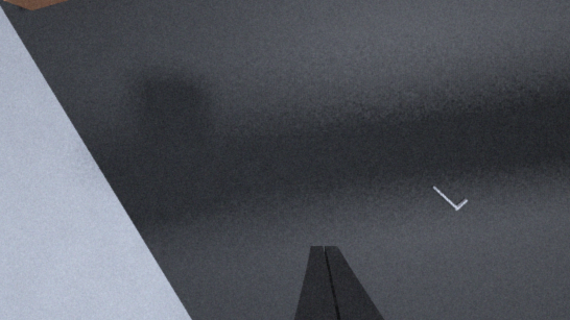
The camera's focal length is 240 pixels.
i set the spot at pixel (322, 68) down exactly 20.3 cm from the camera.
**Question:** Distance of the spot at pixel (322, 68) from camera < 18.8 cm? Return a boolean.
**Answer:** False

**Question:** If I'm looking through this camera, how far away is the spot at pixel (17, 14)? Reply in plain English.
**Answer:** 21.2 cm from the camera.

